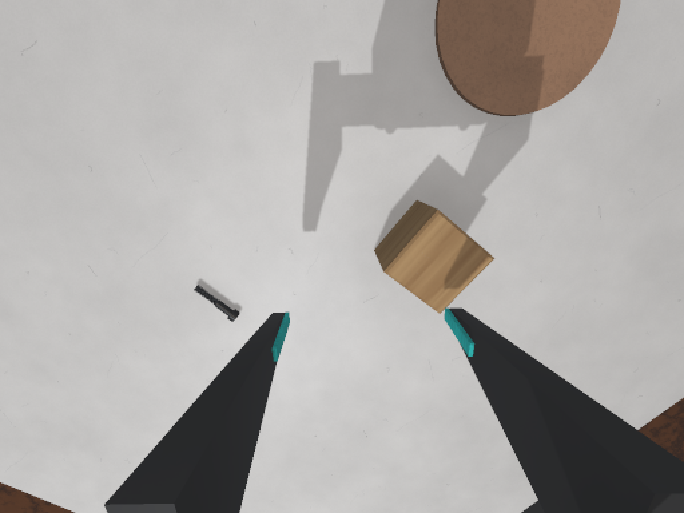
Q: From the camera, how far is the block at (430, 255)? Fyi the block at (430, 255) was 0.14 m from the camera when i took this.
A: 0.14 m
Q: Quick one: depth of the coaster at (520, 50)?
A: 0.144 m
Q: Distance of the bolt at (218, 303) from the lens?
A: 0.182 m
